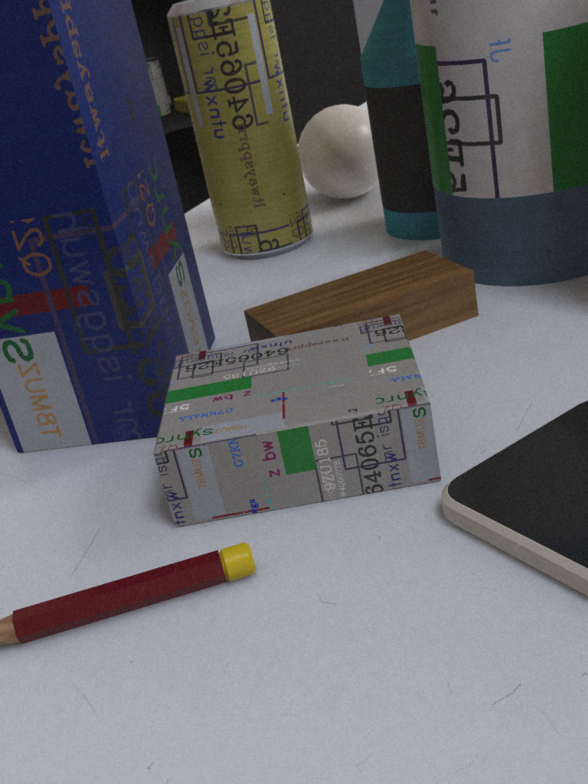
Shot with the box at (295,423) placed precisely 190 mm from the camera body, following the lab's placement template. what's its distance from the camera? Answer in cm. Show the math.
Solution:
Distance ≈ 19.0 cm (from the question)
There's nothing to calculate: the depth is 19.0 cm.
